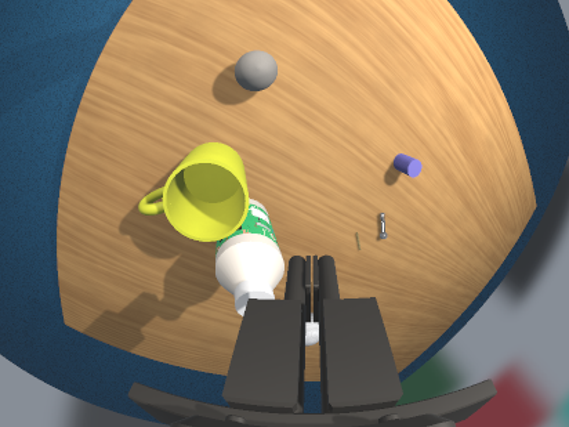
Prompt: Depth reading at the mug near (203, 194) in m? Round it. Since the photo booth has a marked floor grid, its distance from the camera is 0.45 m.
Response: 0.45 m

